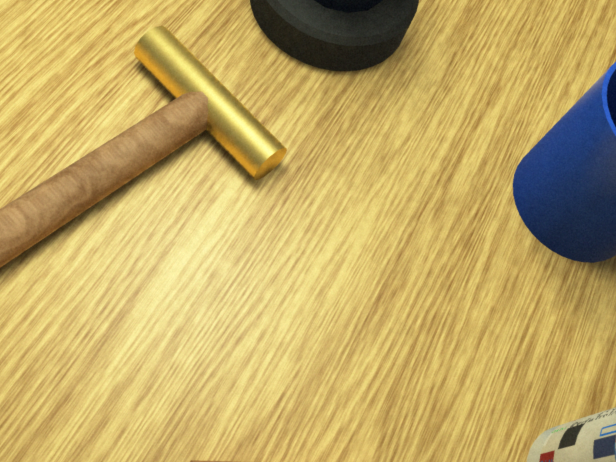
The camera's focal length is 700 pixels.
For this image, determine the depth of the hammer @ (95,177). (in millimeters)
381 mm

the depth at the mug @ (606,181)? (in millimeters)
386 mm

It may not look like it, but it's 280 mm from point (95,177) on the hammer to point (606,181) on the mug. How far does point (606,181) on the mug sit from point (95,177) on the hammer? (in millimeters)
280 mm

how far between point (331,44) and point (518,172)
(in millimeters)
151 mm

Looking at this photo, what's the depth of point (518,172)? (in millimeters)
464 mm

